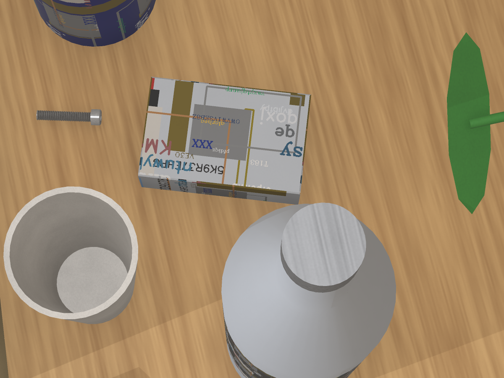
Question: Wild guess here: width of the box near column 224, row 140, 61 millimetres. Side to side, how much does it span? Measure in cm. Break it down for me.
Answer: Distance ≈ 79.3 cm
Endpoints: (217, 195), (230, 85)
Size in pixels = √((230 − 217)² + (195 − 85)²) = 111 px
Focal length ≈ 1400 px
True size = distance × size in pixels / focal length = 79.3 × 111 / 1400 = 6.3 cm
